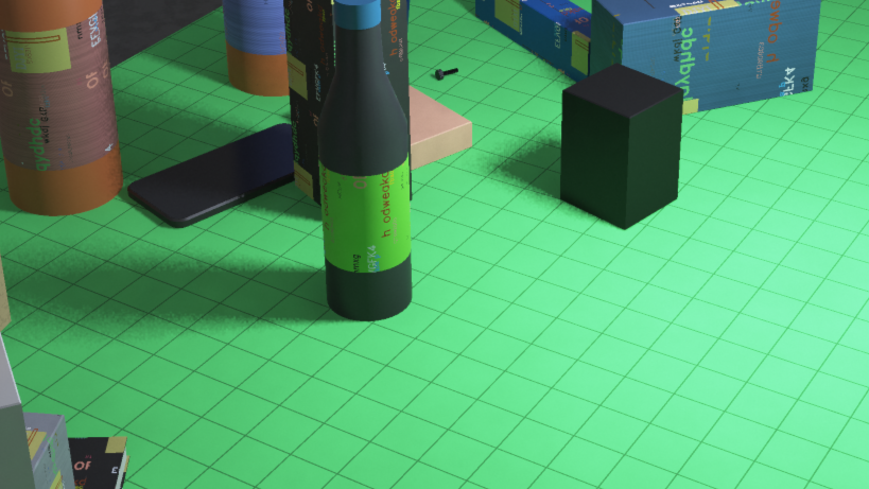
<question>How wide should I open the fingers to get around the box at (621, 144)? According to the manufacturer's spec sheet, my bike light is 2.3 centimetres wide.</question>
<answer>about 8.8 centimetres</answer>
